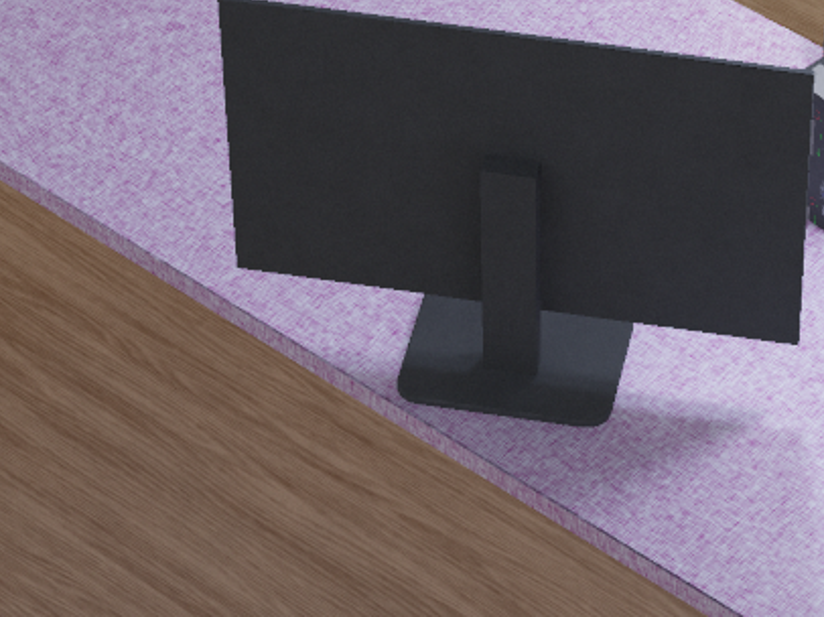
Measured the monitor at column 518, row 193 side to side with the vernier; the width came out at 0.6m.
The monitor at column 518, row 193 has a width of 0.6m.
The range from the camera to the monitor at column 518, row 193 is 4.1m.
